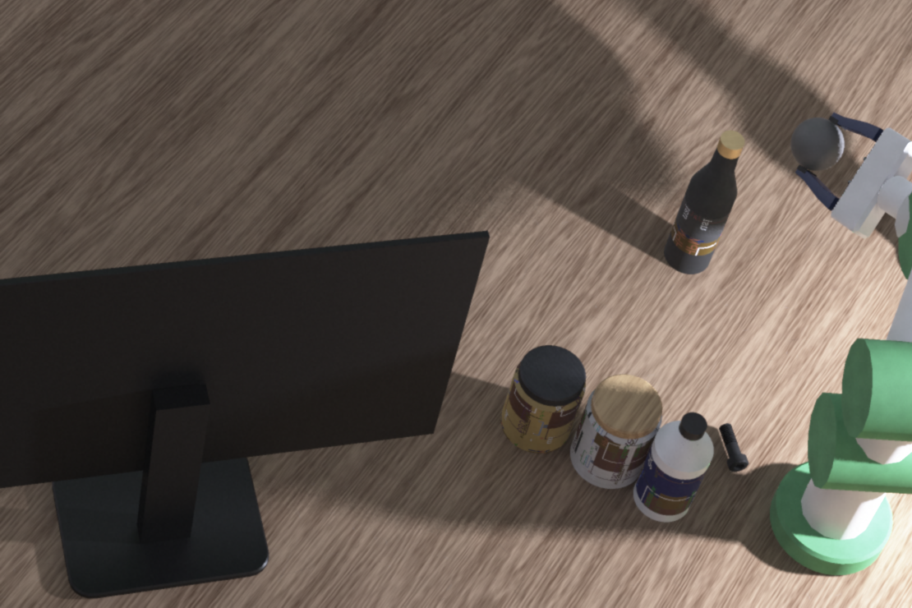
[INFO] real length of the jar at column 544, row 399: 0.13 metres
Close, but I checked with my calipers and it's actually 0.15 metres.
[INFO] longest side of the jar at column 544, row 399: 0.15 metres
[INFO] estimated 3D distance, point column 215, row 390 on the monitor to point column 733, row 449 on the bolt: 0.79 metres
